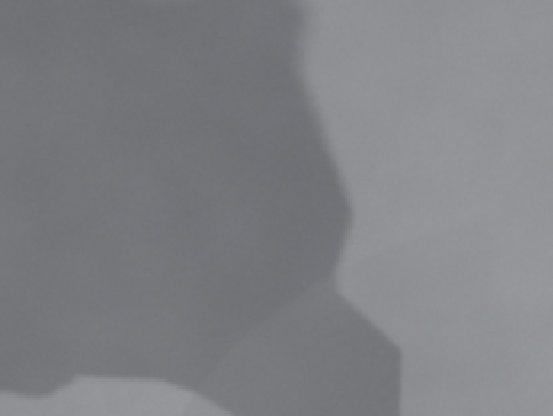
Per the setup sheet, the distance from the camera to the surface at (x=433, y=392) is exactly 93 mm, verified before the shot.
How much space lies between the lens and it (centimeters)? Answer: 9.3 cm
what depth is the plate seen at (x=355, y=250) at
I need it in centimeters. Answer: 8.5 cm
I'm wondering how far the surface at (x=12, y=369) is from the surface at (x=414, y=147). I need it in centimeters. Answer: 6.1 cm
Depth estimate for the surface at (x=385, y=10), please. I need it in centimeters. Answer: 6.5 cm
